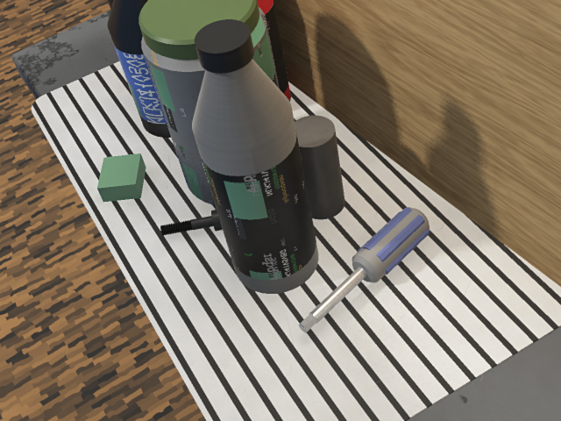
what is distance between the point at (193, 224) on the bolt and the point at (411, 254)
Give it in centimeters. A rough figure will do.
16 centimetres

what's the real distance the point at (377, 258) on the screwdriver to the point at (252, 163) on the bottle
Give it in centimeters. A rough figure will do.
12 centimetres

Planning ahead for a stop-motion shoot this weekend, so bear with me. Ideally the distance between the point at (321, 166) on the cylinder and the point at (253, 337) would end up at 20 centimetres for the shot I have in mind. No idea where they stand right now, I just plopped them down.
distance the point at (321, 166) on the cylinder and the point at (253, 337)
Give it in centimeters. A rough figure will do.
12 centimetres

